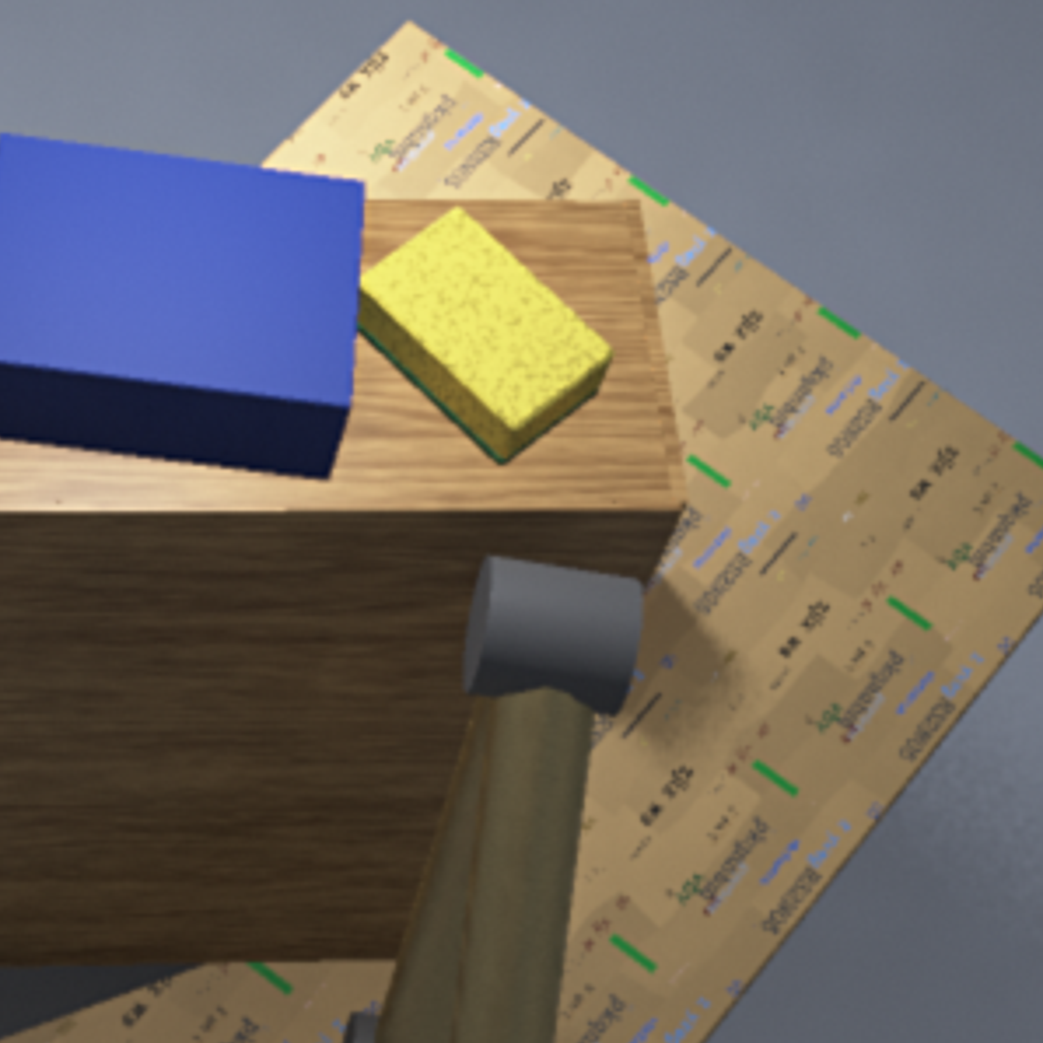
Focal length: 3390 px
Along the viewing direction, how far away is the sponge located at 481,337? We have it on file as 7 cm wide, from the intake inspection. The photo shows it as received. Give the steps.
True size ≈ 7.0 cm, as given
Opposite edges: (425, 392), (534, 278)
Size in the image = √((534 − 425)² + (392 − 278)²) = 158 px
Distance from the camera = focal length × true size / size in the image = 3390 × 7.0 / 158 = 150.2 cm
